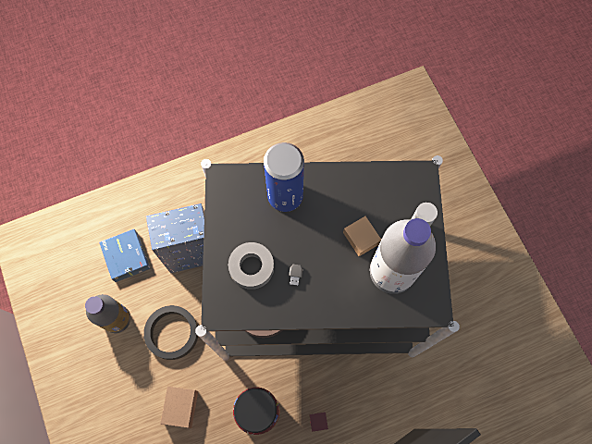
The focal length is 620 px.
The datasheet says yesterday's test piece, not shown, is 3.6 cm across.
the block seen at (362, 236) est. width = 4.1 cm.
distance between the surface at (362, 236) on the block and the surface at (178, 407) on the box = 49 cm.
